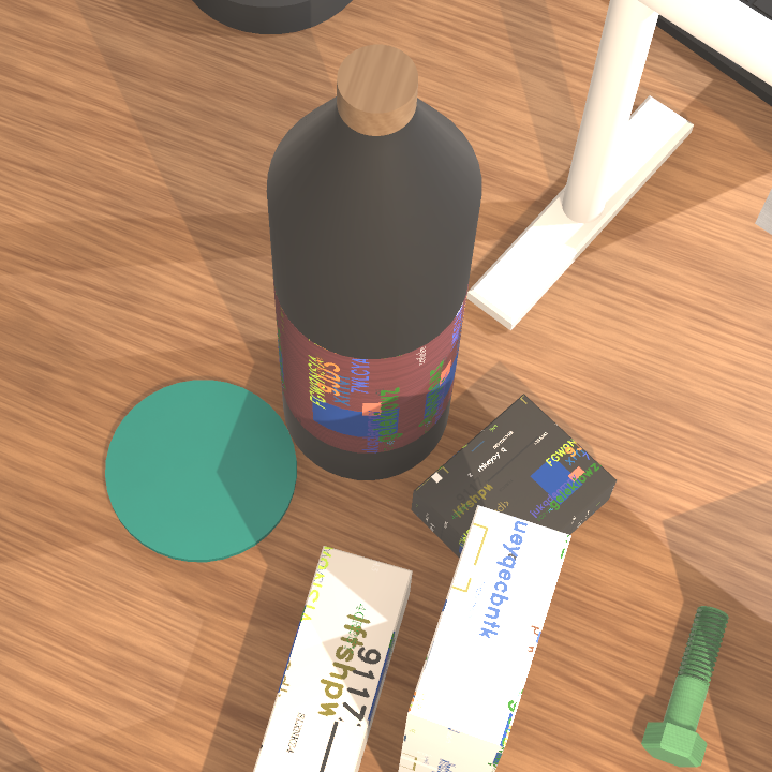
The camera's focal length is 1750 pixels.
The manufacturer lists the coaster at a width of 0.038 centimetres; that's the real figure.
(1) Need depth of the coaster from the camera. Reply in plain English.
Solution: 92 centimetres from the camera.
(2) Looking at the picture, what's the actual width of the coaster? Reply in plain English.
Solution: It looks closer to 10.1 centimetres, so I'd double-check that 0.038 centimetres.
